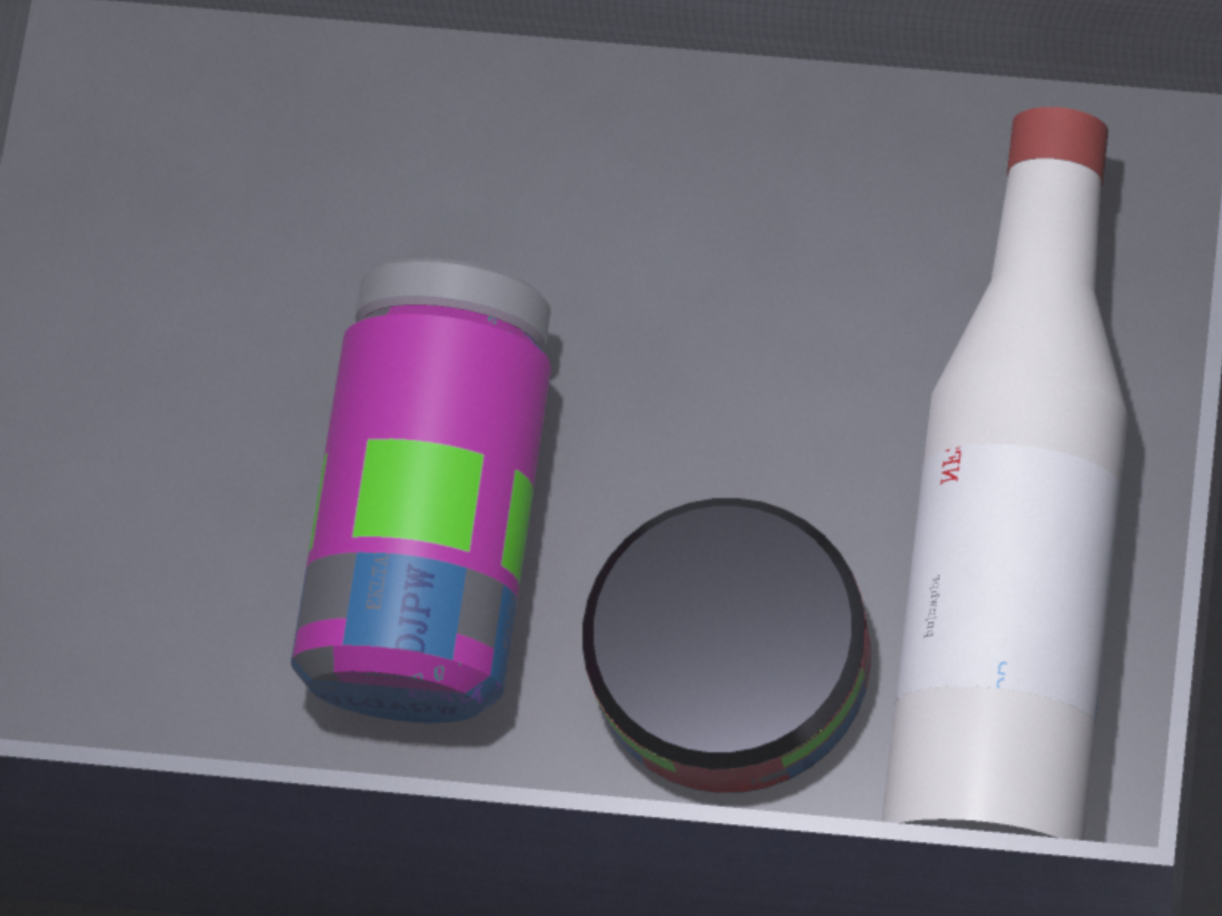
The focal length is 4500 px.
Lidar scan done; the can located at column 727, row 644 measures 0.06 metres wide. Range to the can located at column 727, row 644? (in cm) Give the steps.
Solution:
Real span ≈ 6.0 cm (as stated)
Edge pixels: (594, 693), (860, 596)
Span in pixels = sqrt((860 - 594)^2 + (693 - 596)^2) = 283 px
Distance = focal length * real span / span in pixels = 4500 * 6.0 / 283 = 95.4 cm
